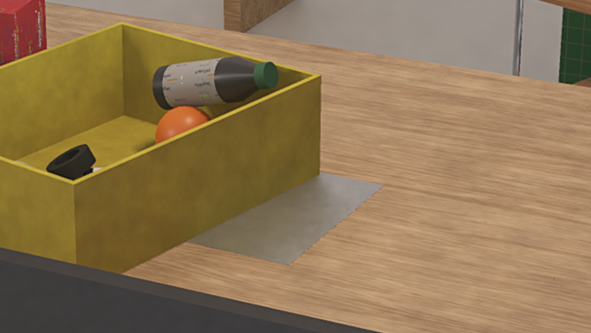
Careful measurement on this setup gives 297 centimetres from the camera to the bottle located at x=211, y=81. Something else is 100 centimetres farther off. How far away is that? 397 centimetres
